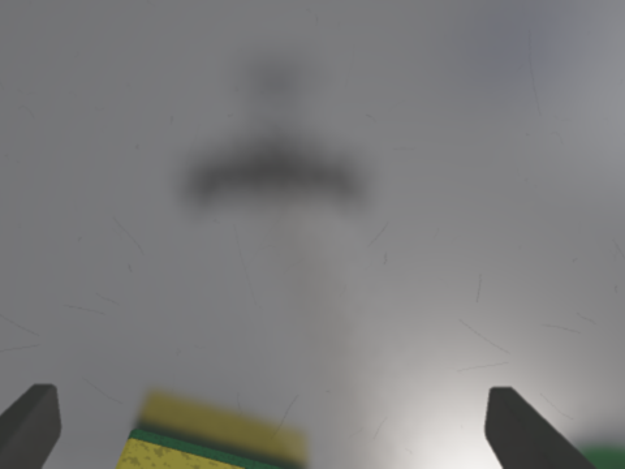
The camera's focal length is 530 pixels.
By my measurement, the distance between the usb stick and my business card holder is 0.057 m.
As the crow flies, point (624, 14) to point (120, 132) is 0.198 m.
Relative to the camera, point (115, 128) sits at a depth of 0.204 m.
